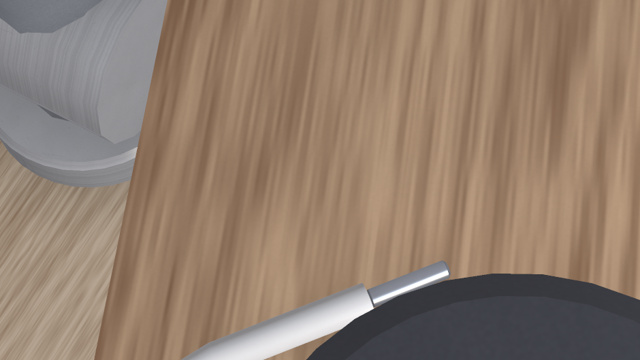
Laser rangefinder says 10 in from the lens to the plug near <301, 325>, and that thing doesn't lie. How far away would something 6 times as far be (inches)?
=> 60 in
